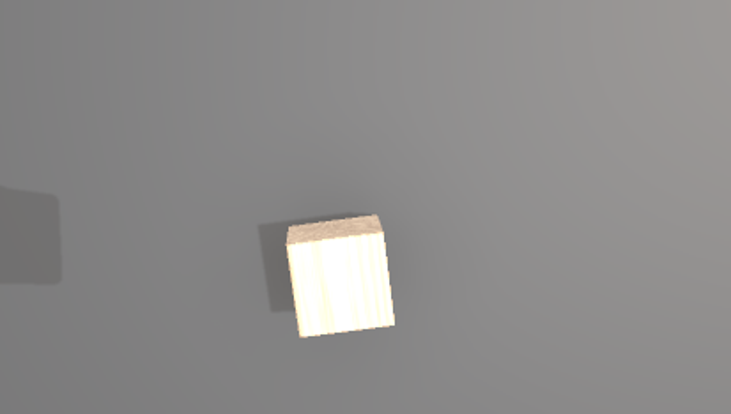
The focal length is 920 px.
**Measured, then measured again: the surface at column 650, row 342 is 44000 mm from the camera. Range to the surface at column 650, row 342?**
44000 mm can't be right. It looks like about 322 mm.

